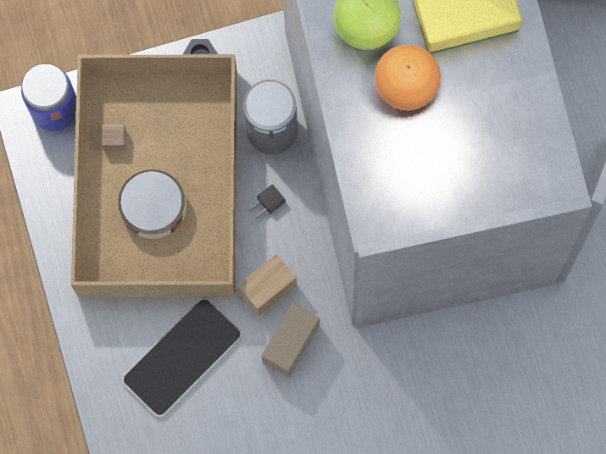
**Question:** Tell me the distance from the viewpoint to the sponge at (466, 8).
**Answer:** Around 228 cm

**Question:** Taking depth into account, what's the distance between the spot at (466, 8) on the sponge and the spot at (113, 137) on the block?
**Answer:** Around 60 cm

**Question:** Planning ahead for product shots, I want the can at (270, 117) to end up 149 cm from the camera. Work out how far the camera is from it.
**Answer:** Around 259 cm

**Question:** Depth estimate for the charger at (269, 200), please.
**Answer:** Around 267 cm

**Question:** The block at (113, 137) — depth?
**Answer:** Around 268 cm

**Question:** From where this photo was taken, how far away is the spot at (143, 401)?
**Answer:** Around 262 cm

